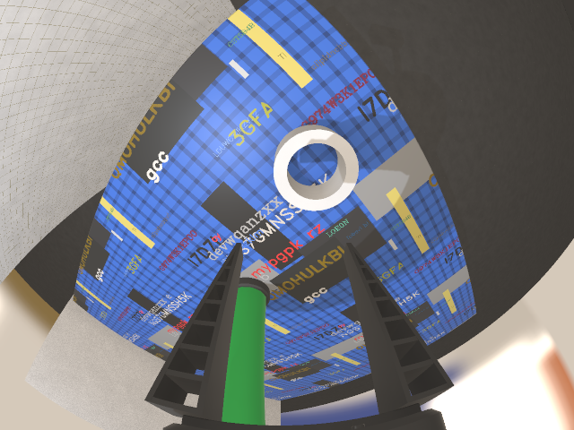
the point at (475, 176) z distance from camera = 1163 millimetres
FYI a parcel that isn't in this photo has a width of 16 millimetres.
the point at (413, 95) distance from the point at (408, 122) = 152 millimetres
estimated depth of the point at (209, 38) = 226 millimetres
